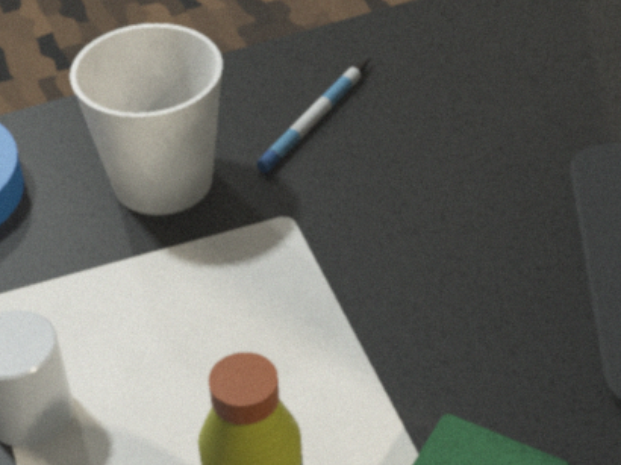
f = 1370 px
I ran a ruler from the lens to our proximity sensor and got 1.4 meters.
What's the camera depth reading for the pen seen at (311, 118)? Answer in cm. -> 91
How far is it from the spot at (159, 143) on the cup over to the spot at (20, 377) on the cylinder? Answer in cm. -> 18.2
